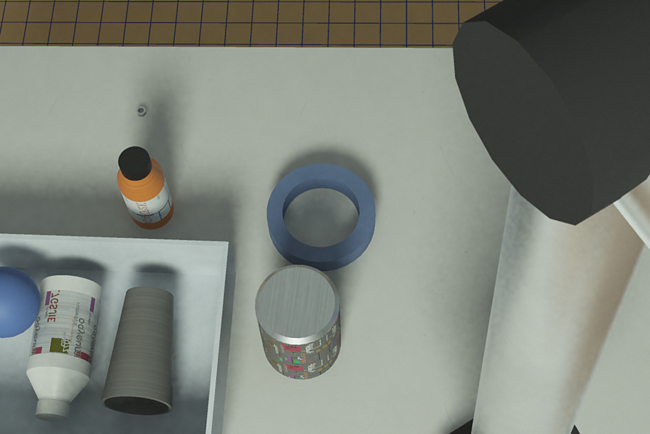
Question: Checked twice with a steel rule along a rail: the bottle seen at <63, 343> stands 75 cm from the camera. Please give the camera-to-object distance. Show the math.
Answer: Distance = 75.0 cm (your figure)
No estimate is needed, so the answer is 75.0 cm.
